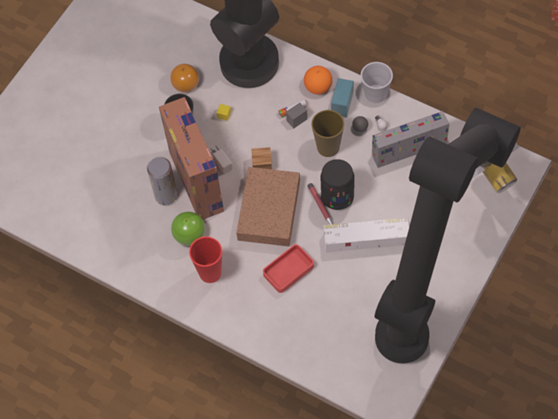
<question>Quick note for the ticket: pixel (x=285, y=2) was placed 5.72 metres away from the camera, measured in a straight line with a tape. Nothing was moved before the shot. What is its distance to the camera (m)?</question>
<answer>5.72 metres</answer>
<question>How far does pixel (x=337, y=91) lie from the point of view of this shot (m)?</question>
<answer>Around 3.98 metres</answer>
